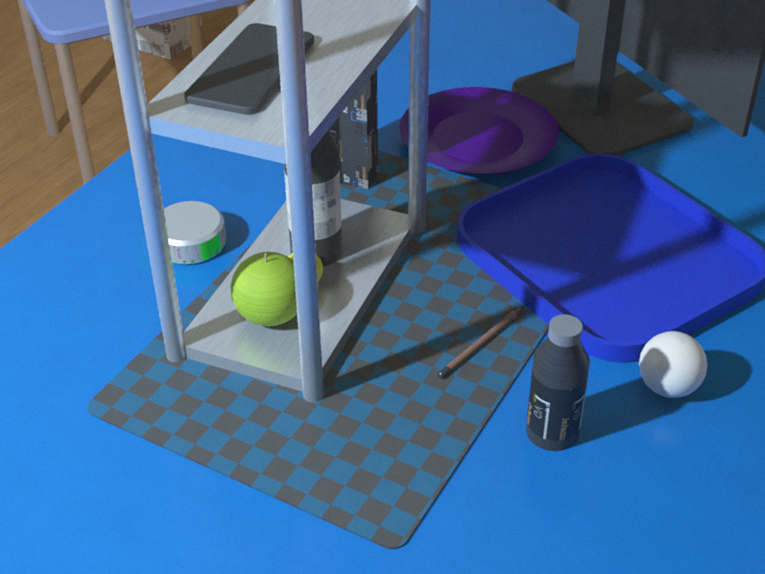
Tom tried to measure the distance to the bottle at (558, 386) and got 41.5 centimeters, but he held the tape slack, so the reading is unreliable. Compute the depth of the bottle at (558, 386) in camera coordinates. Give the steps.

Physical span ≈ 5.1 cm
Edges: (531, 379), (586, 386)
Apparent span = √((586 - 531)² + (386 - 379)²) = 55 px
Focal length ≈ 1180 px
Distance from the camera = focal length · physical span / apparent span = 1180 · 5.1 / 55 = 109.4 cm
